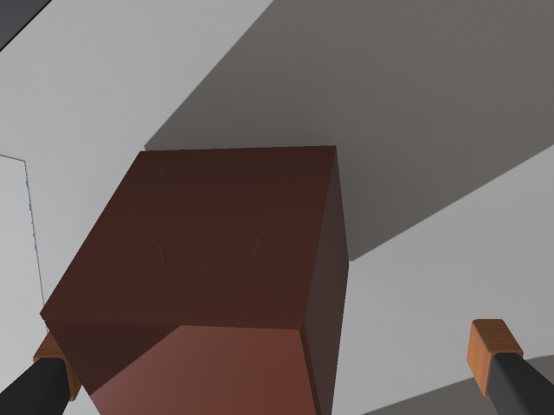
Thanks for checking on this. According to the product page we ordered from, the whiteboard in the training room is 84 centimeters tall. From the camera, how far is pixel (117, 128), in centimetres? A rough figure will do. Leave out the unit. 16
